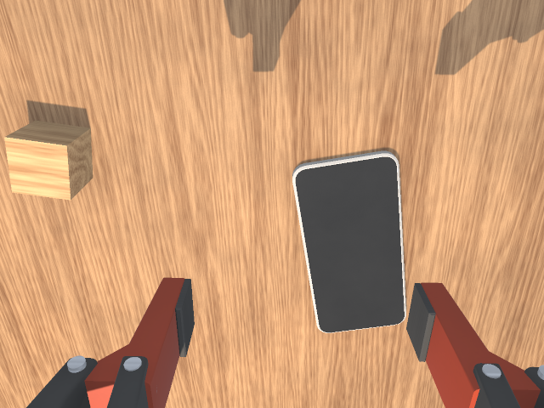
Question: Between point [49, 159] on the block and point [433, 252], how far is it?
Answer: 28.7 cm

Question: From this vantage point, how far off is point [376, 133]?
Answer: 30.2 cm

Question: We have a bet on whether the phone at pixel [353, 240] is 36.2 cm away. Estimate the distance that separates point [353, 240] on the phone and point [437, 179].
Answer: 7.6 cm

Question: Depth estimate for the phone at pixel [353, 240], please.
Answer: 33.1 cm

